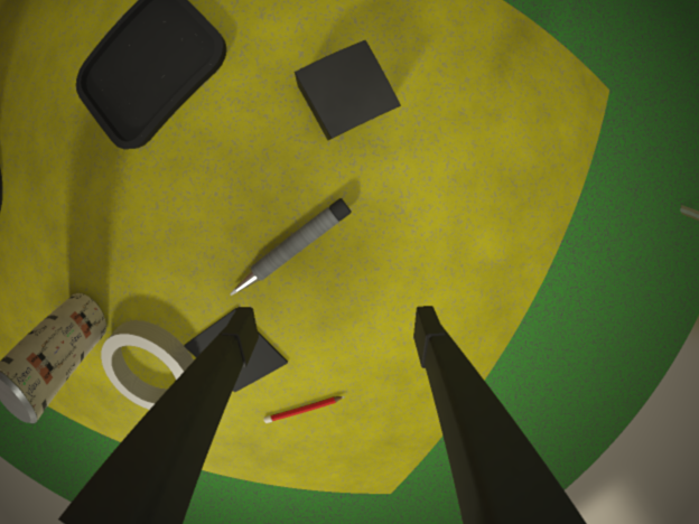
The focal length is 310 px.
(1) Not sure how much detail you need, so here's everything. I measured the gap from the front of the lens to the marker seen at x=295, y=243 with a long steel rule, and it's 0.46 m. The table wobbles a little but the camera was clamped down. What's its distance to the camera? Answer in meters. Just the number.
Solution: 0.46
